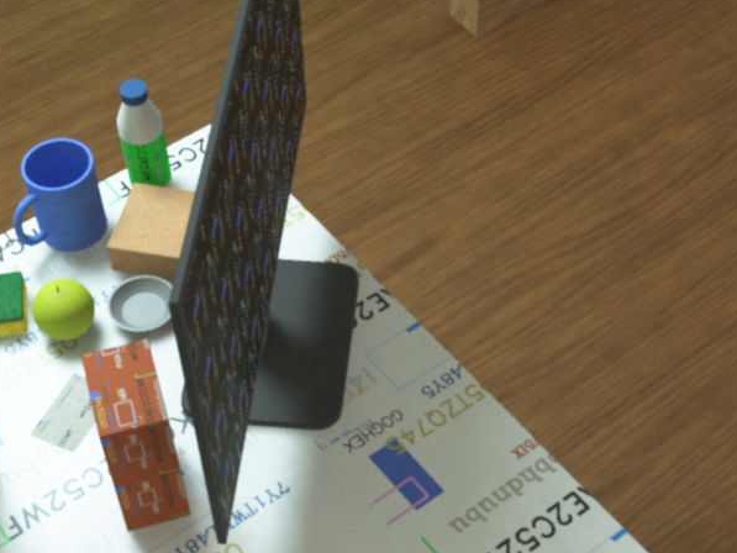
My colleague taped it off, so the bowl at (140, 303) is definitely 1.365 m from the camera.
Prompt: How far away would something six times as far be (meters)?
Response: 8.19 metres

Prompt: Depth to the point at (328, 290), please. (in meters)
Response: 1.364 metres

